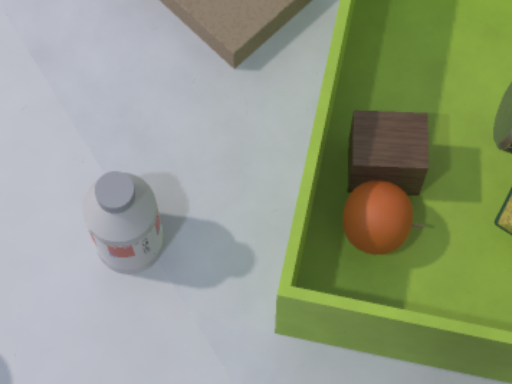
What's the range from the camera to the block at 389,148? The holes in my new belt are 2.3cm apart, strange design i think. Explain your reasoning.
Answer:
Physical span ≈ 6.5 cm
Opposite edges: (348, 153), (427, 153)
Apparent span = 427 - 348 = 79 px
Focal length ≈ 1250 px
Distance = focal length × physical span / apparent span = 1250 × 6.5 / 79 = 102.8 cm
